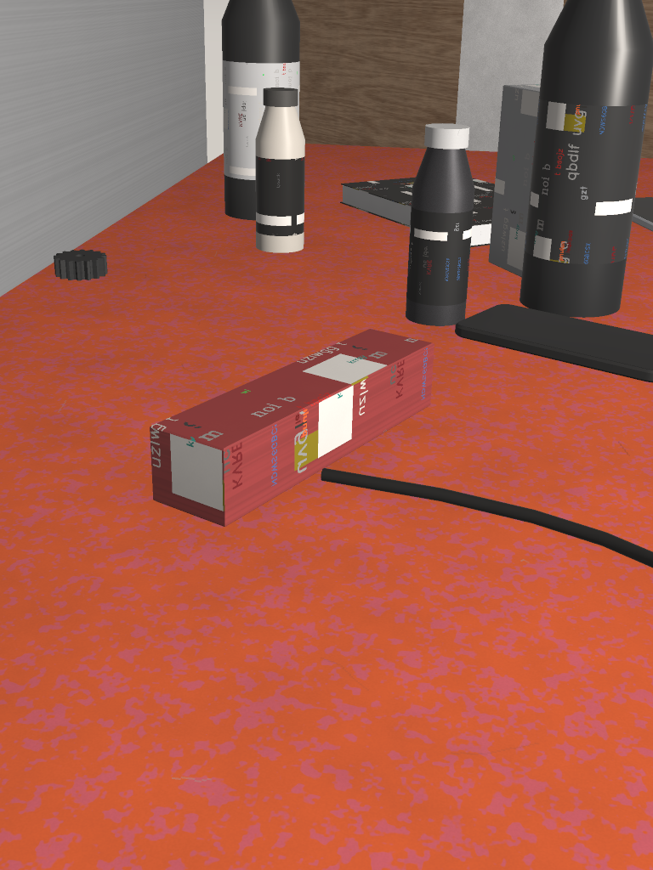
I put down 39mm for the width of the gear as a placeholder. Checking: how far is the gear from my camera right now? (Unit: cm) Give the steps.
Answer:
Actual size ~ 4.1 cm
Endpoints: (55, 266), (106, 263)
Size in the image = sqrt((106 - 55)**2 + (266 - 263)**2) = 51 px
Focal length ~ 1060 px
Depth = focal length * actual size / size in the image = 1060 * 4.1 / 51 = 85.2 cm
